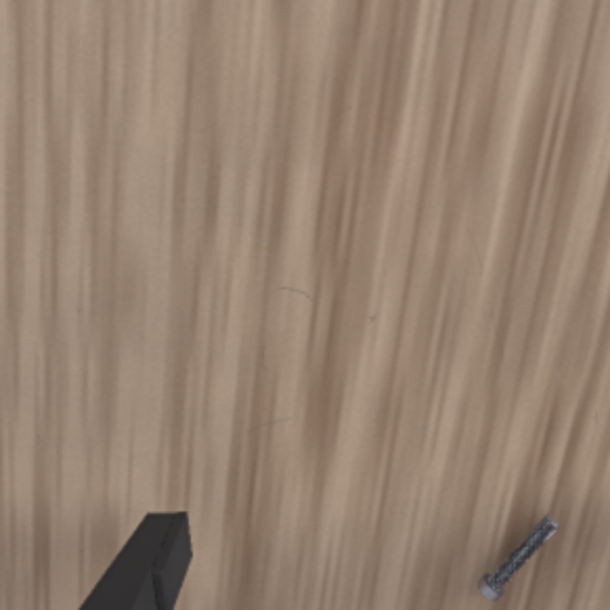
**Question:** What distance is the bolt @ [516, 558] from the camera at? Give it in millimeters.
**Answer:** Approx. 184 mm

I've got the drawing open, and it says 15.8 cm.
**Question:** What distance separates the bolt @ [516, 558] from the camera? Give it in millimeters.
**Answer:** 158 mm

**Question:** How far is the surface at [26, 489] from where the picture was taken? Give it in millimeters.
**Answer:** Approx. 165 mm

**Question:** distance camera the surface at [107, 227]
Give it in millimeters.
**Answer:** Approx. 145 mm

